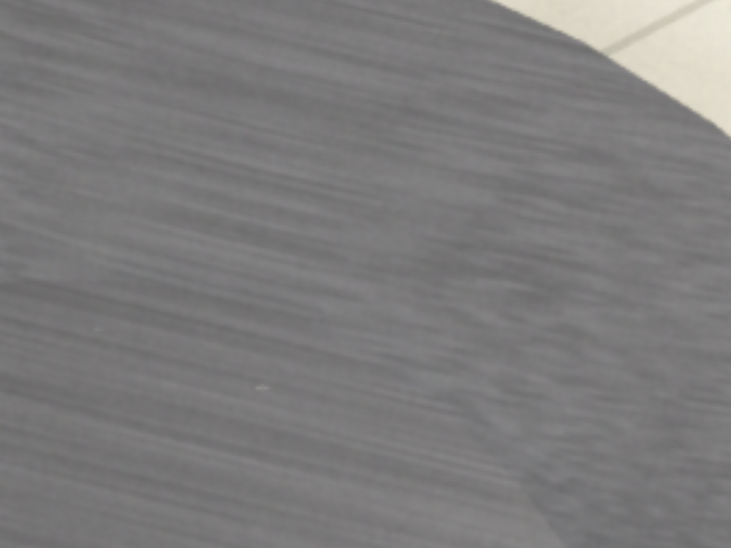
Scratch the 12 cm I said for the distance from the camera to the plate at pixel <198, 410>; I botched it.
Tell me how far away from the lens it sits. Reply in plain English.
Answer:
About 12.9 cm from the camera.
